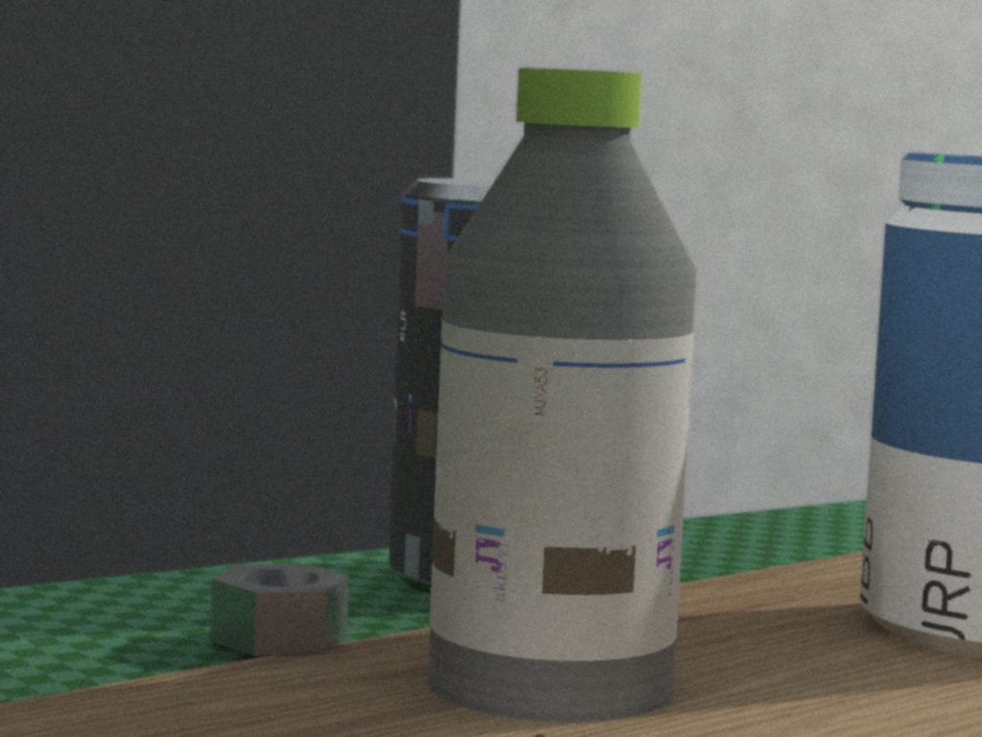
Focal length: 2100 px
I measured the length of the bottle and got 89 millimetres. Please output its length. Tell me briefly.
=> The span of the bottle along its longest direction is 89 millimetres.
